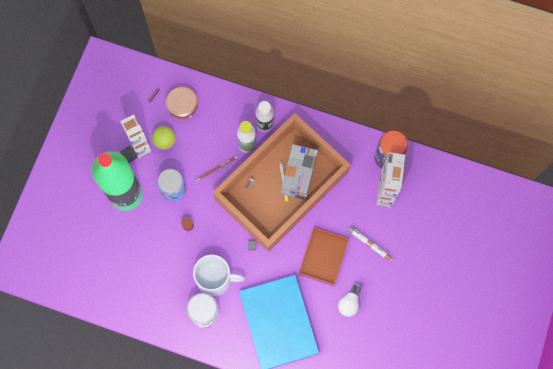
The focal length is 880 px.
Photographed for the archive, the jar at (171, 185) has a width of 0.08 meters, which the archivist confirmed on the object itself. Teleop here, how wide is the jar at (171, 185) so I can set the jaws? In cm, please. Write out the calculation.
Real span ≈ 8.0 cm (from the question)
So the width is 8.0 cm.
